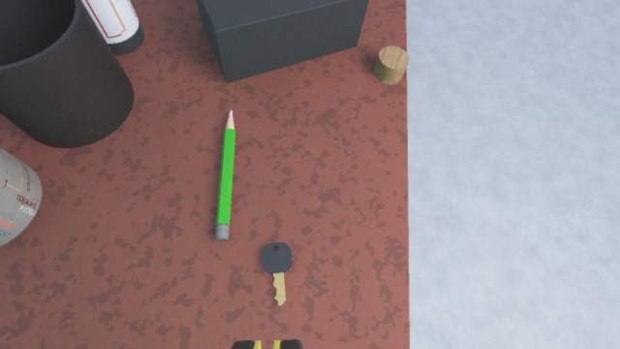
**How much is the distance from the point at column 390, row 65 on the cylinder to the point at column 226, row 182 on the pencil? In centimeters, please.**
18.2

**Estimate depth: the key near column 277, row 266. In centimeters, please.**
24.7

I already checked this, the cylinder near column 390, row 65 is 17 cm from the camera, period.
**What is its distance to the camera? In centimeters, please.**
17

